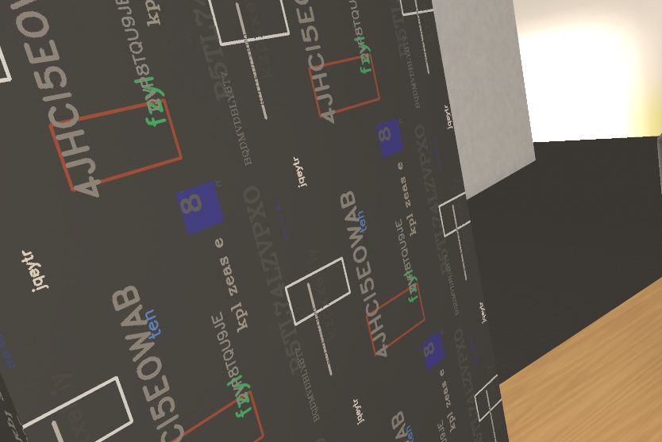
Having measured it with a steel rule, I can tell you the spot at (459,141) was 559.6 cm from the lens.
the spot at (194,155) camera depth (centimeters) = 18.8
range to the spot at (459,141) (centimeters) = 559.6
